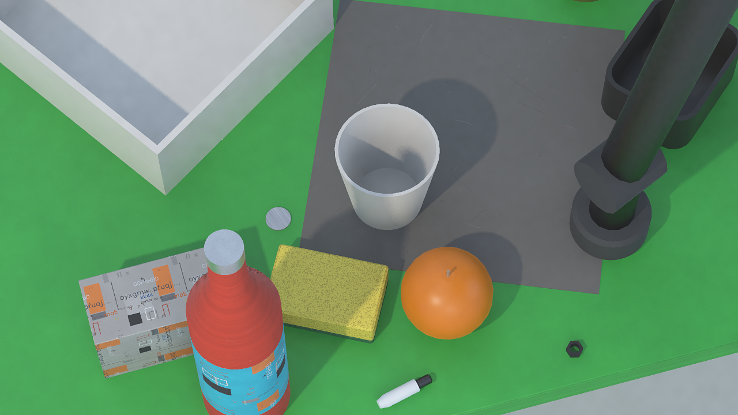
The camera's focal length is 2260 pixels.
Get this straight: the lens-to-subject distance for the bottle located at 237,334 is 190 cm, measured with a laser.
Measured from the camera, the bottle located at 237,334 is 190 cm away.
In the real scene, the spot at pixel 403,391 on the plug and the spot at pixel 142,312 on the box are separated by 25 cm, point to point.
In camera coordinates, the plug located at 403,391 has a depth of 210 cm.
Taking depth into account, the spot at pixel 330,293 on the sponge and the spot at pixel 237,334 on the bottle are 23 cm apart.
